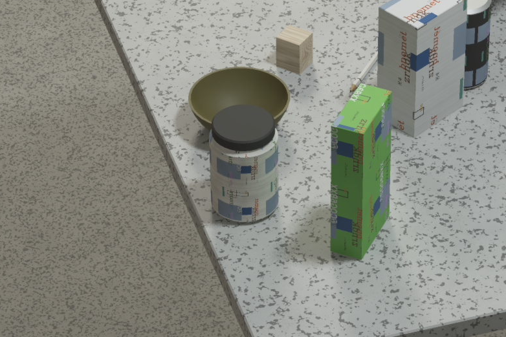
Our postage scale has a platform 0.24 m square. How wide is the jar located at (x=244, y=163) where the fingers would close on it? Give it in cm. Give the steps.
Depth ≈ 294.4 cm
Edge pixels: (210, 163), (278, 162)
Size in the image = √((278 - 210)² + (163 - 162)²) = 68 px
Focal length ≈ 2540 px
True size = depth × size in the image / focal length = 294.4 × 68 / 2540 = 7.9 cm
